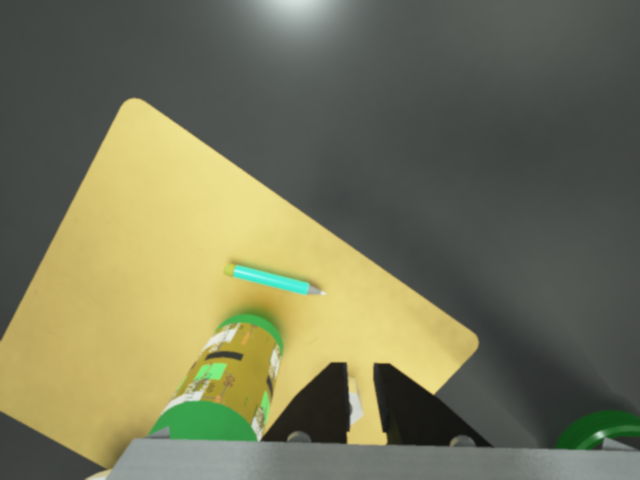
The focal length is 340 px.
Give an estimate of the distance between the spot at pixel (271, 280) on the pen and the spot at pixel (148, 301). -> About 4.5 inches.
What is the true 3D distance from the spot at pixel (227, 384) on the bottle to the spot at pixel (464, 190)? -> About 8.6 inches.
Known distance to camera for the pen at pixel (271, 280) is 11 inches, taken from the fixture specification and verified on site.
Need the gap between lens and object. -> 11 inches.
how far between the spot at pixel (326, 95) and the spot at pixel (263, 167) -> About 2.8 inches.
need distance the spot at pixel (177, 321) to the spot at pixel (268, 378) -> About 4.3 inches.
